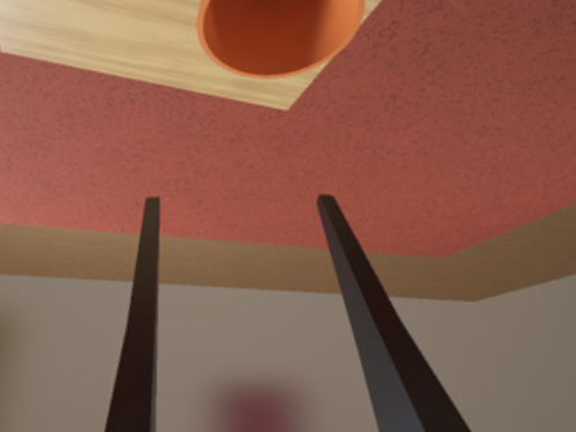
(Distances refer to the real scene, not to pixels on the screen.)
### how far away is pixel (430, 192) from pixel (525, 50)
Roughly 267 millimeters.

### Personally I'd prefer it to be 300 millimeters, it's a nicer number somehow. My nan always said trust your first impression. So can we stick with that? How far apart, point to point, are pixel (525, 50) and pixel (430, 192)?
Roughly 267 millimeters.

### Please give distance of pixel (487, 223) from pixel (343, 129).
Roughly 394 millimeters.

